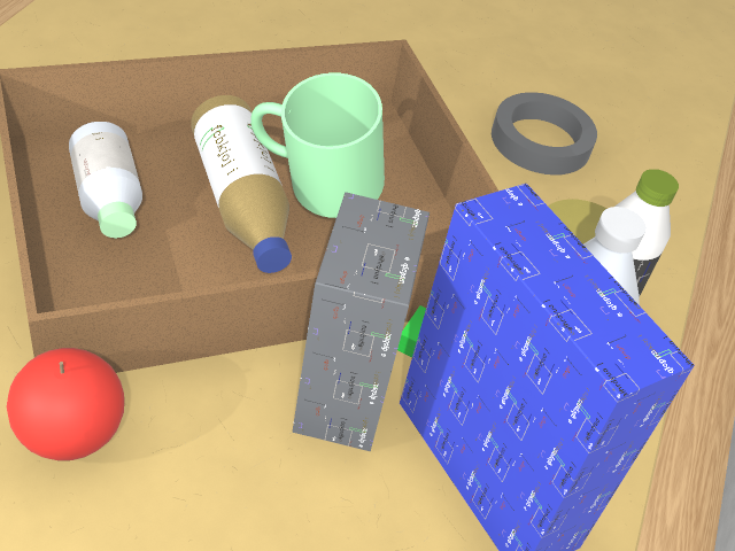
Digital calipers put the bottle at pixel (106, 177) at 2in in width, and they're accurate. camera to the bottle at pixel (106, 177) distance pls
Roughly 32.3in.

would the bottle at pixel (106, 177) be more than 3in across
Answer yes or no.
No.

